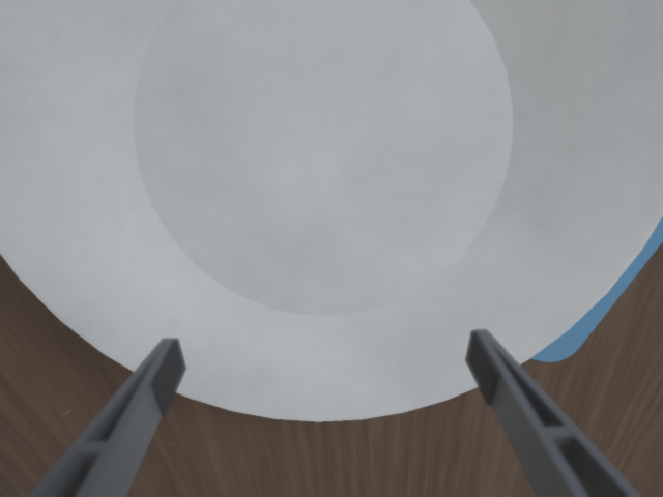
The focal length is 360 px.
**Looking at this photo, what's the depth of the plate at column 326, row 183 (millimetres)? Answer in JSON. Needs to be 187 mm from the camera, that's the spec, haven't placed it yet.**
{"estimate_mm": 154}

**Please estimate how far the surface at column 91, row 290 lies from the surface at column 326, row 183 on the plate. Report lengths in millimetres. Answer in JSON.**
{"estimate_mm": 115}

